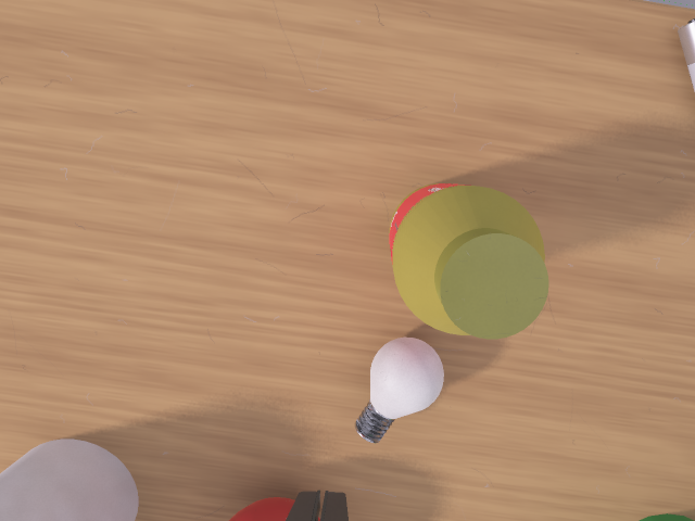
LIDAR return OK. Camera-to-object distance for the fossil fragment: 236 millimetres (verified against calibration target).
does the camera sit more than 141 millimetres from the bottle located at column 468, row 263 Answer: No.
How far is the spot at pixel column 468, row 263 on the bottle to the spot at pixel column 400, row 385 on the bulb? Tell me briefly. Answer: ~110 millimetres
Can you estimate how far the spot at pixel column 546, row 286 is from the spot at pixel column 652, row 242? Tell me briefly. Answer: Looks like 154 millimetres.
